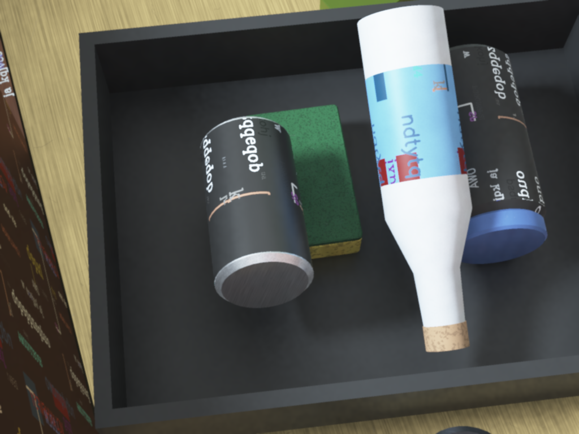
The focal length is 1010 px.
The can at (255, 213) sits 66 cm from the camera.
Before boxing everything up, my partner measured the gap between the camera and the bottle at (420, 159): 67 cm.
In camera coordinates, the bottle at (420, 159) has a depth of 67 cm.
